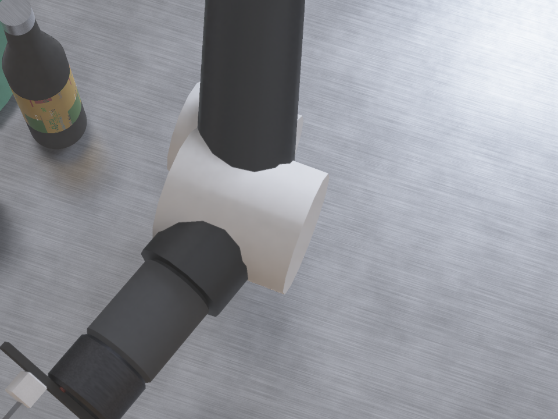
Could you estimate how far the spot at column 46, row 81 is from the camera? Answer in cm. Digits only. 111.5
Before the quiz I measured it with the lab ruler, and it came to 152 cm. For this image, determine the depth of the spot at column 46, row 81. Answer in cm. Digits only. 152
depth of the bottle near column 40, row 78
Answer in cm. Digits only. 151.3
